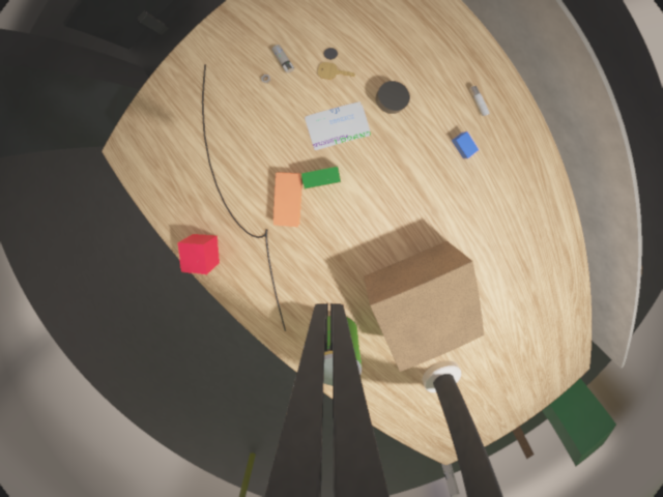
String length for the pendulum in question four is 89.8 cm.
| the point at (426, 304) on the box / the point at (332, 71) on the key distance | 35.9 cm |
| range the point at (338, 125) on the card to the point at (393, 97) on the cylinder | 8.9 cm |
